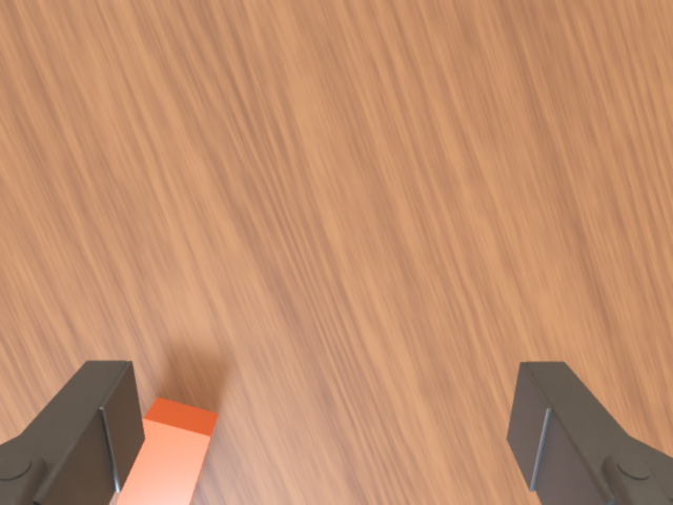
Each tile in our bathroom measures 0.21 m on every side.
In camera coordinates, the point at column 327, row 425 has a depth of 0.25 m.
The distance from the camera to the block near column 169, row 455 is 0.22 m.
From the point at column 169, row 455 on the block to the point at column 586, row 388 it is 0.18 m.
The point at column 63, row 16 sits 0.22 m from the camera.
